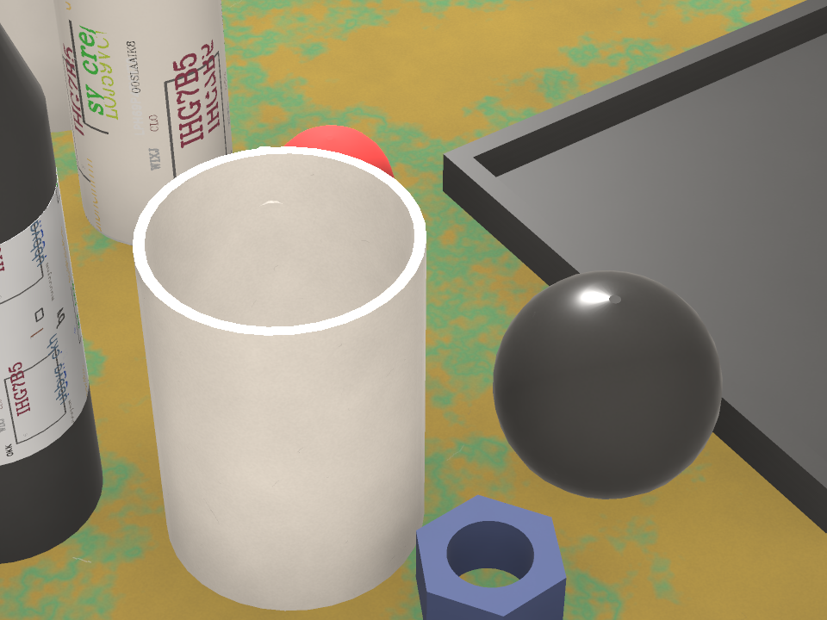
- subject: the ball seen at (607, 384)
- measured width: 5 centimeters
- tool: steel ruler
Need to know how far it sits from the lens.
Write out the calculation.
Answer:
Real span ≈ 5.0 cm, as given
Endpoints: (493, 384), (722, 384)
Span in pixels = 722 − 493 = 229 px
Focal length ≈ 1950 px
Depth = focal length × real span / span in pixels = 1950 × 5.0 / 229 = 42.6 cm
